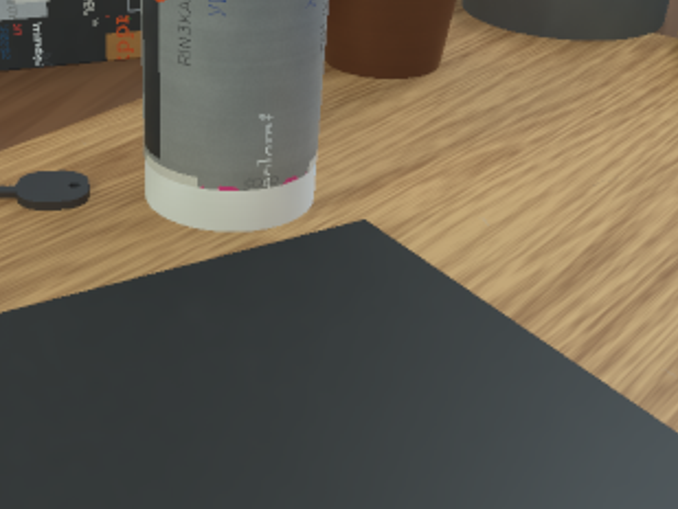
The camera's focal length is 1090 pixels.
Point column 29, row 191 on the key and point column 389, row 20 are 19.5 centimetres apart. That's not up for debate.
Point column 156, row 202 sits 38.2 centimetres from the camera.
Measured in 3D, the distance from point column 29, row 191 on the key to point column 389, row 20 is 19.5 centimetres.
